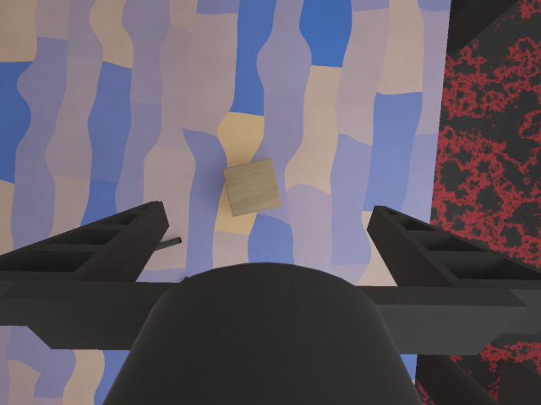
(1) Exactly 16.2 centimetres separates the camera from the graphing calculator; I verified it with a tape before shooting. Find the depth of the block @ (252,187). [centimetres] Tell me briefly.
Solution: I'd estimate 17.7 centimetres.
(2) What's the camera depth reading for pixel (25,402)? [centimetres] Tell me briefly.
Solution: The camera is 22.6 centimetres from pixel (25,402).
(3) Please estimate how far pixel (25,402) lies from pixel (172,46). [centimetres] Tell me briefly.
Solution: 41.6 centimetres or so.
